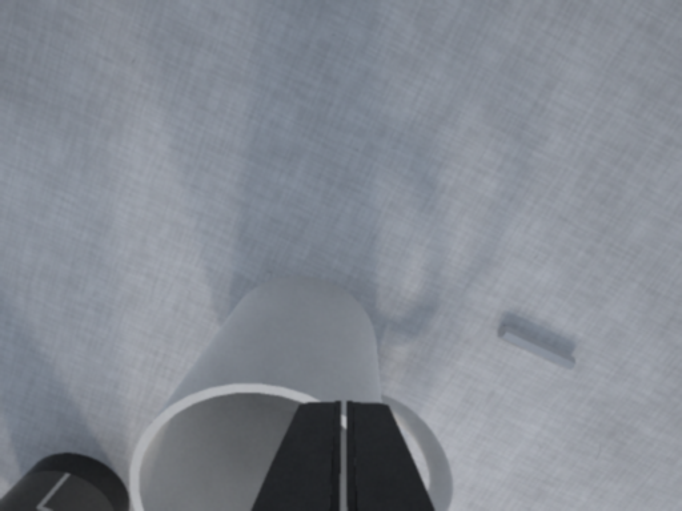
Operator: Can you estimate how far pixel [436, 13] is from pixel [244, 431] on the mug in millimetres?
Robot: about 217 mm
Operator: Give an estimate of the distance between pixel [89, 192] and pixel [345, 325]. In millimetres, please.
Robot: about 148 mm
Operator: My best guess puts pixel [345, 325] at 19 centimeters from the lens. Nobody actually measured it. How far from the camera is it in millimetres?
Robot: about 185 mm
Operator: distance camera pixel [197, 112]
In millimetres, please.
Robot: about 203 mm
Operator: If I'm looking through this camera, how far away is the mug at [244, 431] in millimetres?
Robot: about 212 mm
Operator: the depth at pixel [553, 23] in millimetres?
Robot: about 187 mm
